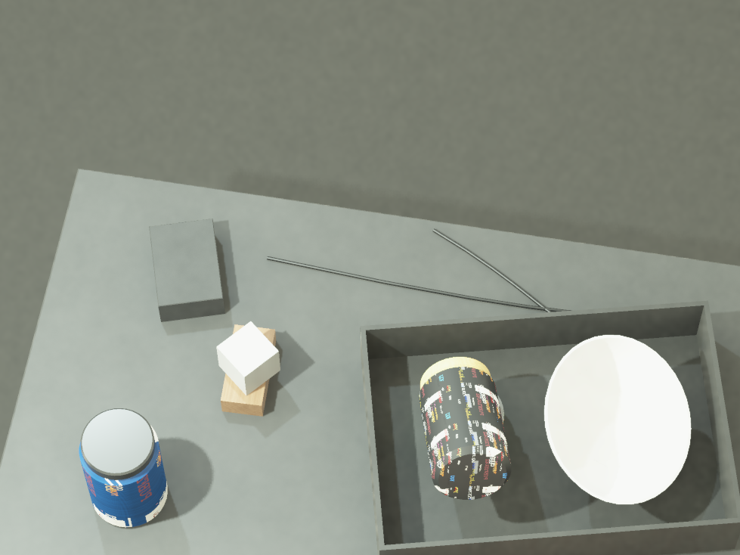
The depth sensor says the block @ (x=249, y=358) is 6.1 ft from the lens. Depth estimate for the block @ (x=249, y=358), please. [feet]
6.1 ft

